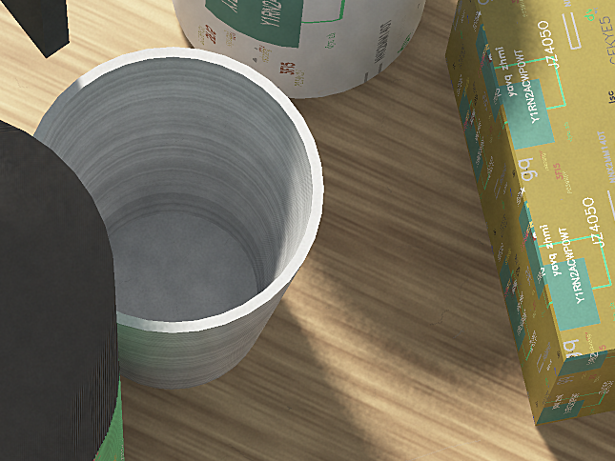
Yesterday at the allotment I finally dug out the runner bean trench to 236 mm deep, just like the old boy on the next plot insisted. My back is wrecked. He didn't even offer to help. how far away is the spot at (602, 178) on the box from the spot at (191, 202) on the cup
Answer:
Roughly 134 mm
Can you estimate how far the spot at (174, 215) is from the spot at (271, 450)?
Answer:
Roughly 80 mm
